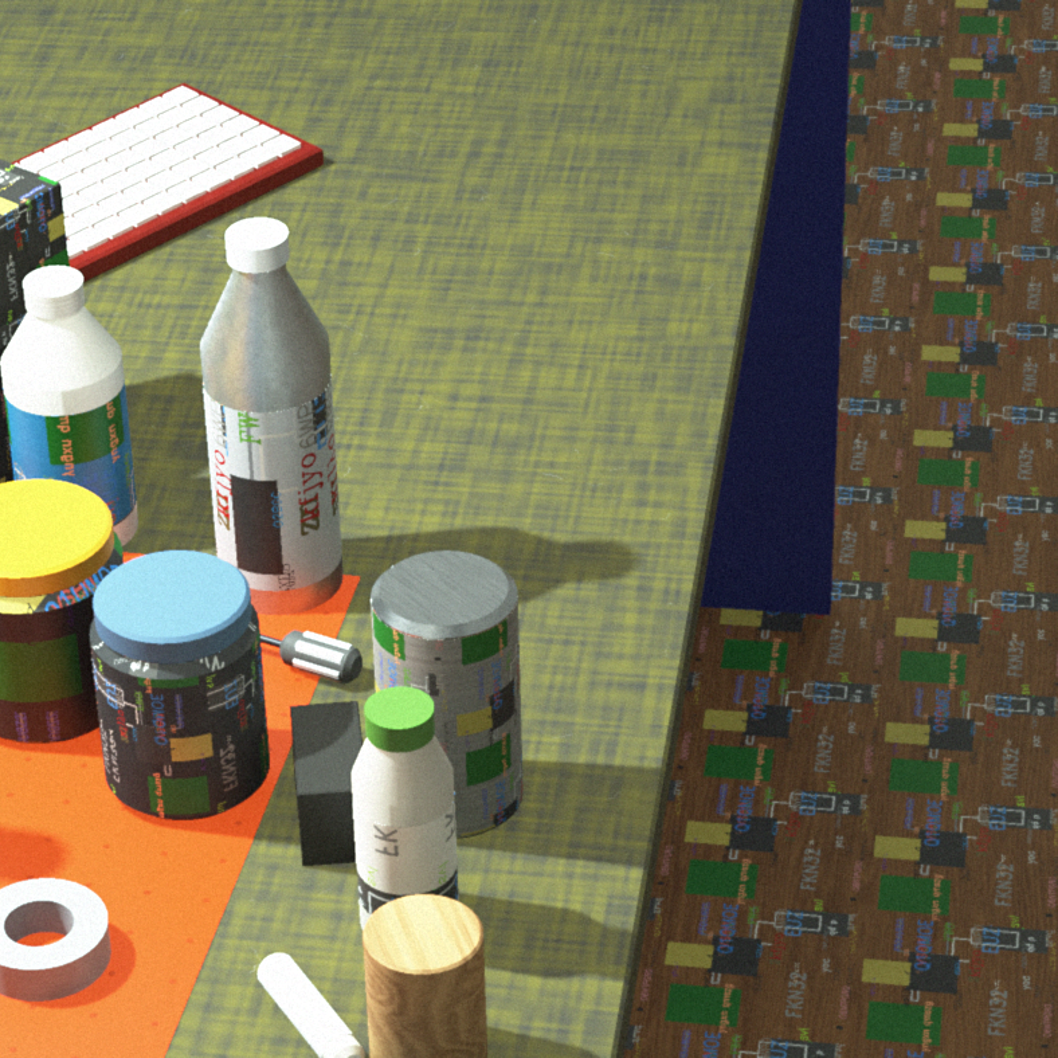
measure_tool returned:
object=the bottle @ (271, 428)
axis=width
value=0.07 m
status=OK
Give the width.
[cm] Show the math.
Physical size = 7.0 cm (from the question)
No estimate is needed, so the answer is 7.0 cm.
